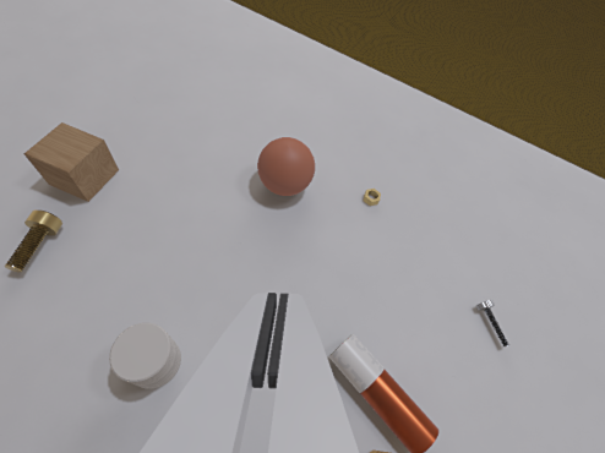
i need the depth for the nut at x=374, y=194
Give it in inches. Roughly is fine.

roughly 11 inches

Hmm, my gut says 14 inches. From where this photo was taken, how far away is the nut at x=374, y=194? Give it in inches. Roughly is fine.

roughly 11 inches

